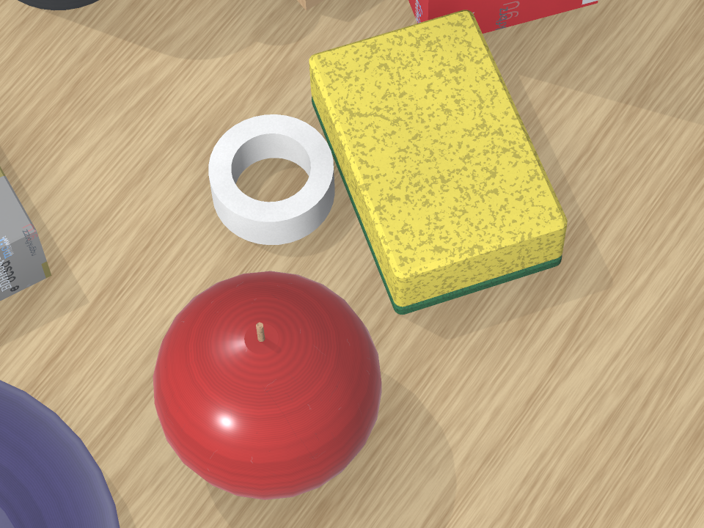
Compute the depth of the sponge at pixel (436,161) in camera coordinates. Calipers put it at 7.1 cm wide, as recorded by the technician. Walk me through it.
Real size ~ 7.1 cm (from the question)
Edges: (348, 194), (524, 124)
Size in pixels = sqrt((524 - 348)**2 + (194 - 124)**2) = 189 px
Focal length ~ 1950 px
Depth = focal length * real size / size in pixels = 1950 * 7.1 / 189 = 73.3 cm
